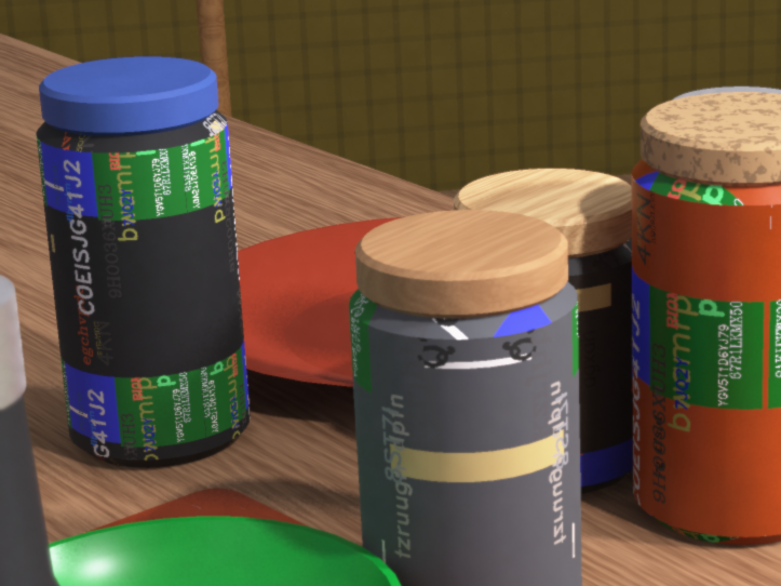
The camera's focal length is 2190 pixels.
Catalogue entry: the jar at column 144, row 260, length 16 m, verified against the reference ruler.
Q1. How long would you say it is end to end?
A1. It looks closer to 16 cm, so I'd double-check that 16 m.

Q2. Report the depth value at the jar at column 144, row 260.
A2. 82.7 cm

